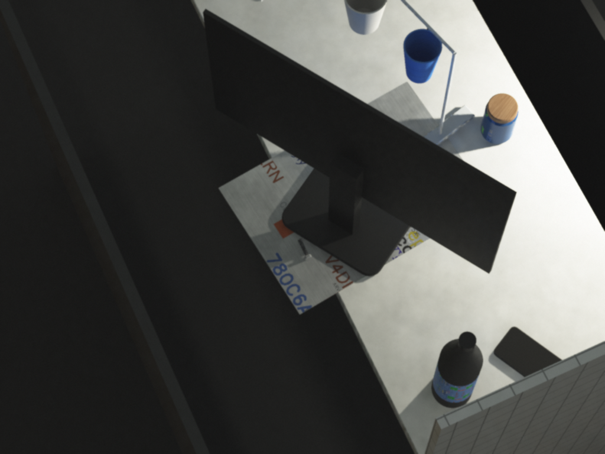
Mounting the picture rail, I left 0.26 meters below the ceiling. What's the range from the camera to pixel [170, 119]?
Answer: ~4 meters.
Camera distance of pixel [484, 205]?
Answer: ~2.5 meters.
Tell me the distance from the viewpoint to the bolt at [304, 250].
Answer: ~2.91 meters.
